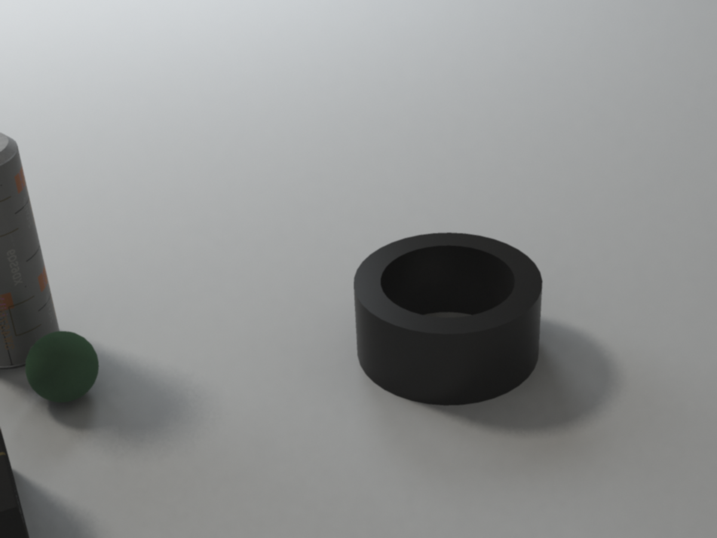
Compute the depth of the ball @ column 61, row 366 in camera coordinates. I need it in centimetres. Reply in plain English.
60 cm or so.
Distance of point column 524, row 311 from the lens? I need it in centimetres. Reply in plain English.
Point column 524, row 311 sits about 59.7 cm away.
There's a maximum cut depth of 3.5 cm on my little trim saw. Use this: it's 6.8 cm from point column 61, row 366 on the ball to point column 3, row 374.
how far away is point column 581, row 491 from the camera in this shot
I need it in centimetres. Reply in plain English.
54.1 cm from the camera.
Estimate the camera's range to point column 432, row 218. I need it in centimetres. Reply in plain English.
The camera is 77.8 cm from point column 432, row 218.
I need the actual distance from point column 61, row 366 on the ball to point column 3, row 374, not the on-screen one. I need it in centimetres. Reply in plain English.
From what you told me, 6.8 cm.
